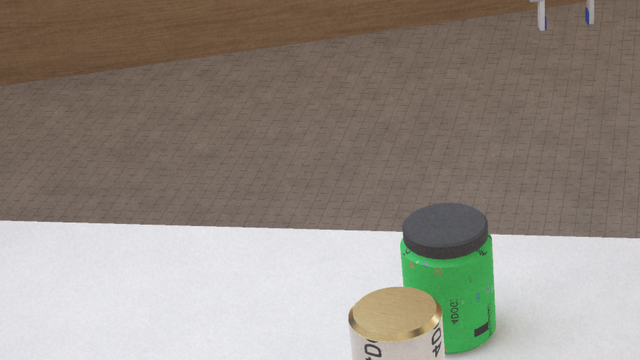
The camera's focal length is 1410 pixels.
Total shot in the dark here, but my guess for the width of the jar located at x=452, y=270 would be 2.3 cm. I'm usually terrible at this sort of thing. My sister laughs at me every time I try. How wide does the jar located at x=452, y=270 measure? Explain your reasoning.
Depth ≈ 121.8 cm
Endpoints: (403, 280), (493, 276)
Size in the image = sqrt((493 - 403)^2 + (280 - 276)^2) = 90 px
True size = depth * size in the image / focal length = 121.8 * 90 / 1410 = 7.8 cm
